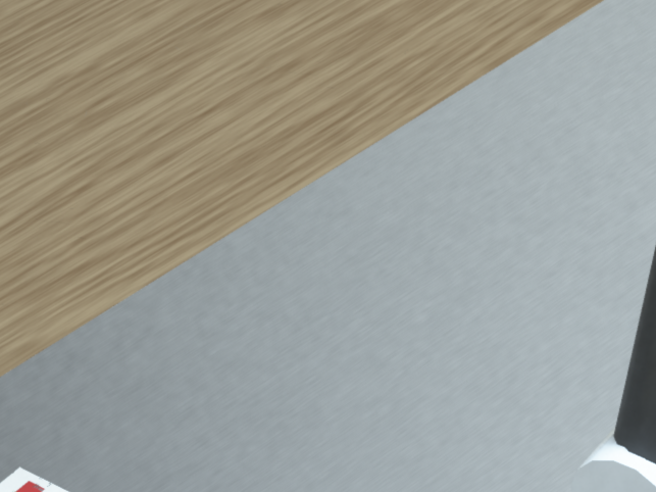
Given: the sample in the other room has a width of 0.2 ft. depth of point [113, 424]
5.8 ft
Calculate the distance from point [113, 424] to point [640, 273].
1.1 ft
